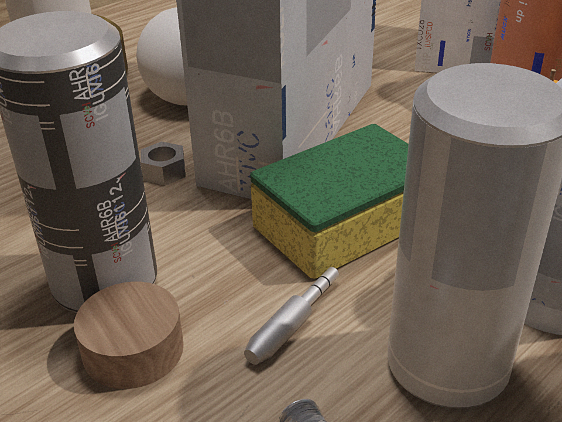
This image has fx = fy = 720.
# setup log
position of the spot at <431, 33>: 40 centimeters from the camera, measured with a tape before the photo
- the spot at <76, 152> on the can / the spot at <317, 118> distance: 14 centimeters
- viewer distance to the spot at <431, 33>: 40 centimeters
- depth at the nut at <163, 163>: 32 centimeters
